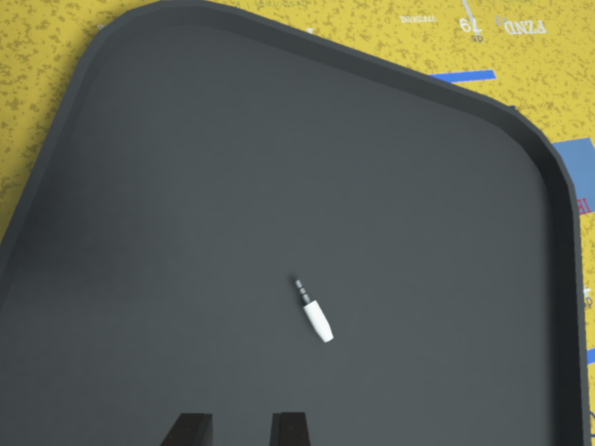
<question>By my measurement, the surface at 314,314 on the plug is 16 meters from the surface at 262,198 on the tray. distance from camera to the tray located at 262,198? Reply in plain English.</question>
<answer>Around 0.26 meters.</answer>
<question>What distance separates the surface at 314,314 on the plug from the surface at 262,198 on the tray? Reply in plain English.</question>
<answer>That 16 meters doesn't fit this picture. I'd estimate 0.07 meters.</answer>
